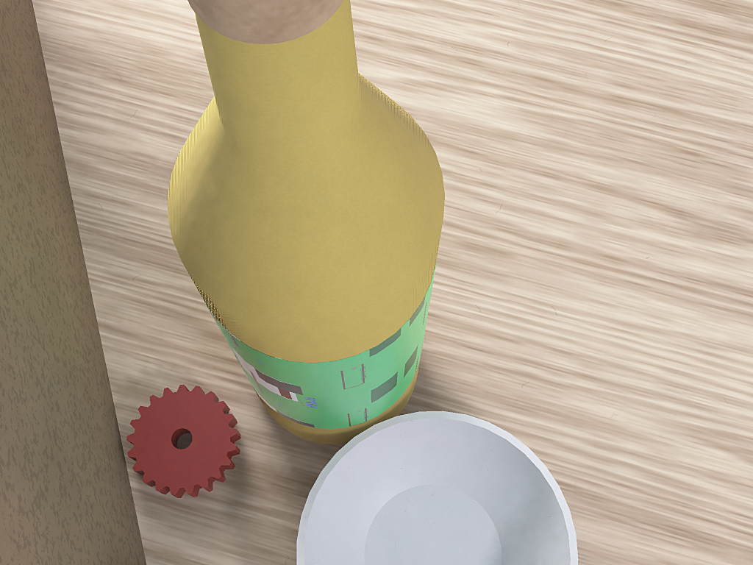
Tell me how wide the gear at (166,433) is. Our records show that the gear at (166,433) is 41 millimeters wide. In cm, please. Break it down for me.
True size = 4.1 cm (your figure)
So the width is 4.1 cm.
